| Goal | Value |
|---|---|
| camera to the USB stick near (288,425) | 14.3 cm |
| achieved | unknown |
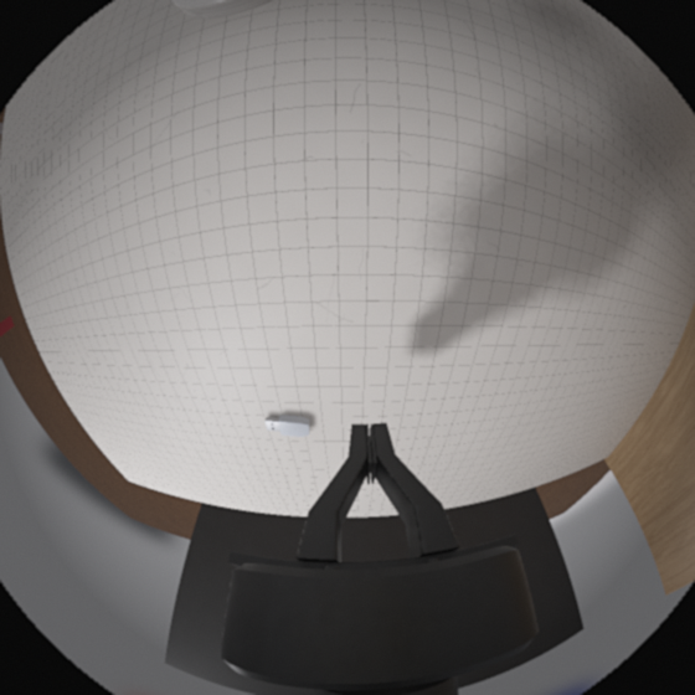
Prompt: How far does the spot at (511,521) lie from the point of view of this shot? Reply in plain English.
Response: Roughly 49.5 cm from the viewpoint.

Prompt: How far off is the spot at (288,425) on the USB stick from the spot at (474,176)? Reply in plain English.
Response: Just about 21 cm.

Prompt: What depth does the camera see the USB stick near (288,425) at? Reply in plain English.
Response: Maybe 19.3 cm.

